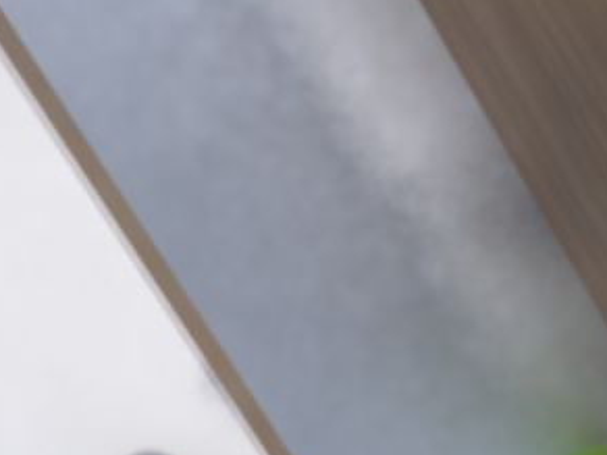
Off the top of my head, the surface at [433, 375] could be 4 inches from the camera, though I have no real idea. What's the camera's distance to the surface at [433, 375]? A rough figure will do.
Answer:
34 inches from the camera.
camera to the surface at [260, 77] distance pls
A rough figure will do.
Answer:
Its depth is about 33 inches.
